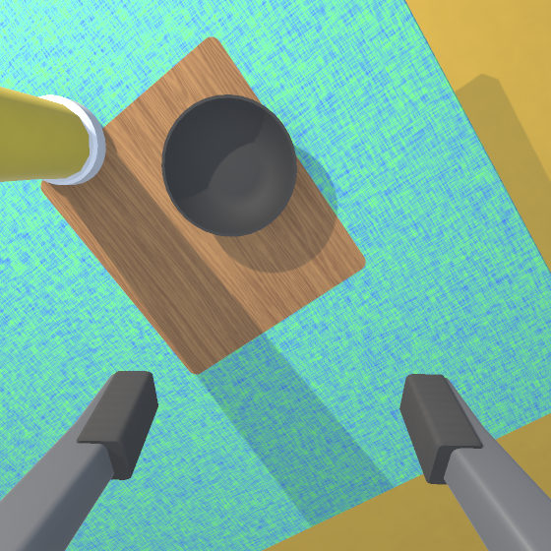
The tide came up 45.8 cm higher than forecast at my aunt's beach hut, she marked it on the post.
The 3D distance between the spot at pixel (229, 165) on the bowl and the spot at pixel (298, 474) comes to 40.6 cm.
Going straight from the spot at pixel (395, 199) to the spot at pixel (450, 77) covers 87.6 cm.
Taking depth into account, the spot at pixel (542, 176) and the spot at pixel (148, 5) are 116.3 cm apart.
